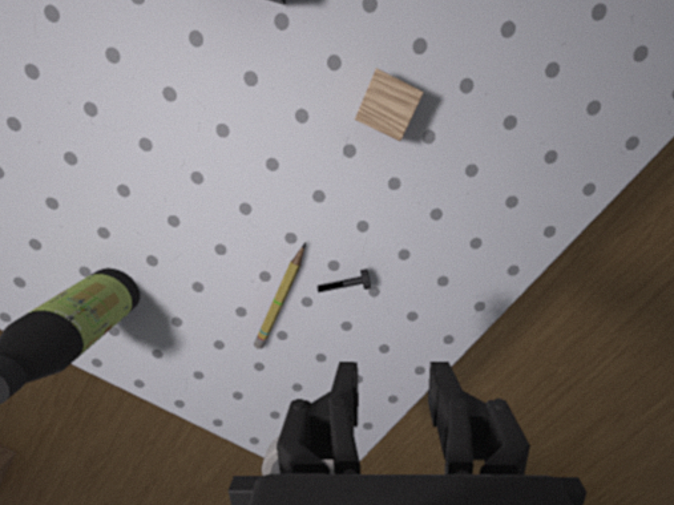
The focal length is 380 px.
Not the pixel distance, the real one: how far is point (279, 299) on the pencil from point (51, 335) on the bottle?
They're about 17 cm apart.
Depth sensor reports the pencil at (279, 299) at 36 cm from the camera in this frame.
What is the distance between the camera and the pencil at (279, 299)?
Depth: 36 cm.
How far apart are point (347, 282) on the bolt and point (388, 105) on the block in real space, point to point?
15.4 cm
